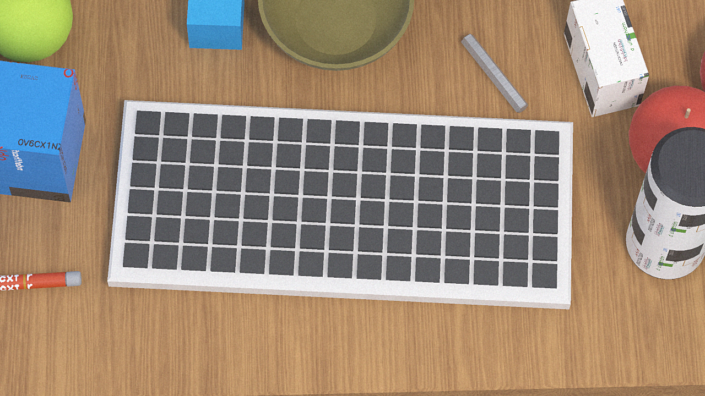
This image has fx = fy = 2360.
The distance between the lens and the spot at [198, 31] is 1.59 m.
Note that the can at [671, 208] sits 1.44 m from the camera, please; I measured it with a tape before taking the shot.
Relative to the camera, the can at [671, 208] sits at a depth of 1.44 m.
